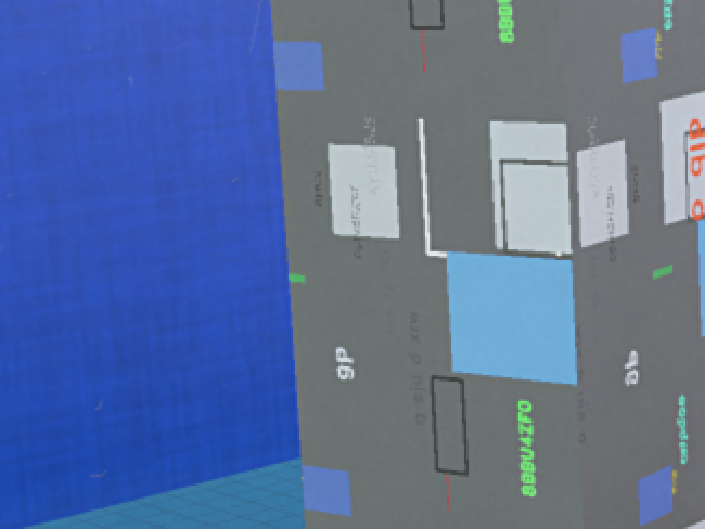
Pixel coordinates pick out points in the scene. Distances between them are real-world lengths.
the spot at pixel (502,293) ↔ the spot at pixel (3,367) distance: 402 mm.
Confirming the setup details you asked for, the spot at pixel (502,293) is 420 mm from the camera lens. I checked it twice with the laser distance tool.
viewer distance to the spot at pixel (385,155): 431 mm.
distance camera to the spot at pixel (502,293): 420 mm.
